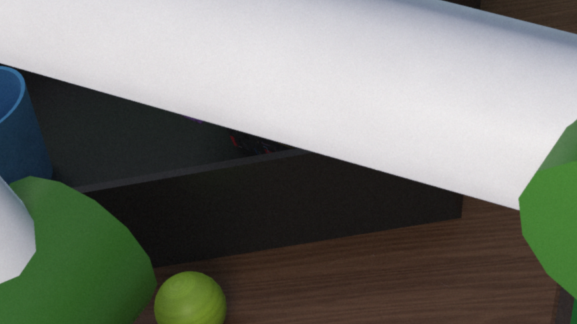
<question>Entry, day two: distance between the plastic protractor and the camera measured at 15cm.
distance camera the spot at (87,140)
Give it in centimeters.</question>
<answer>about 162.8cm</answer>
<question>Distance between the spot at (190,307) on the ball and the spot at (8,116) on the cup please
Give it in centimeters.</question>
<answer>about 22.8cm</answer>
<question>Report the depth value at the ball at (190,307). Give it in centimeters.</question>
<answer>about 140.5cm</answer>
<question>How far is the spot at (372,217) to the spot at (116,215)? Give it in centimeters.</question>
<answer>about 16.8cm</answer>
